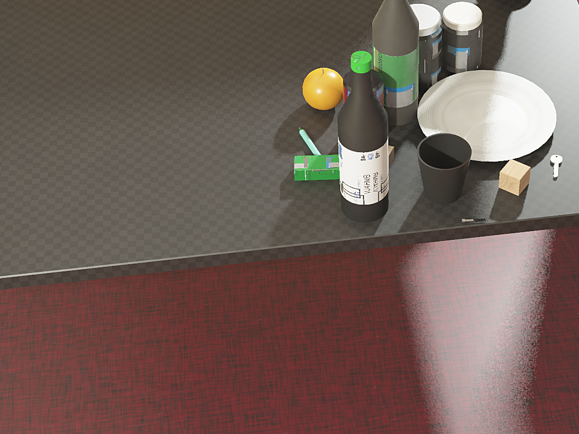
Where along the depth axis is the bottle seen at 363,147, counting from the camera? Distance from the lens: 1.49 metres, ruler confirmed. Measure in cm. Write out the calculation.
Depth ~ 149.0 cm, as given
So the depth is 149.0 cm.
